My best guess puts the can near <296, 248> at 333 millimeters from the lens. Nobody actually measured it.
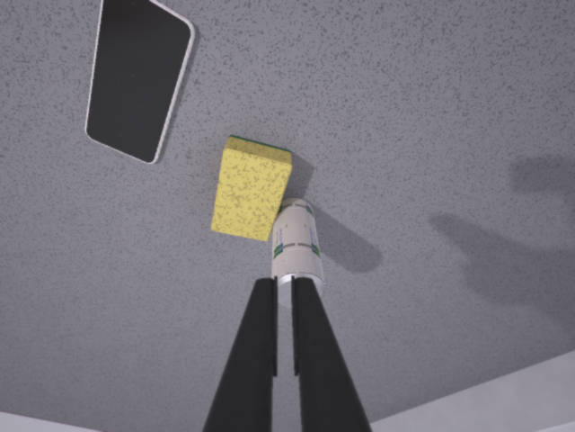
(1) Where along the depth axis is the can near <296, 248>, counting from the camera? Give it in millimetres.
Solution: about 276 millimeters
